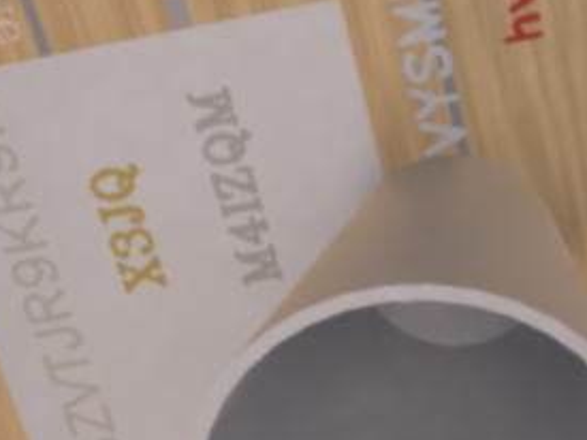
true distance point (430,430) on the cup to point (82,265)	11.9 cm
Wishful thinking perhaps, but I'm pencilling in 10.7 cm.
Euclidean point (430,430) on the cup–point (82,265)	11.9 cm
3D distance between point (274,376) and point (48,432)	13.6 cm
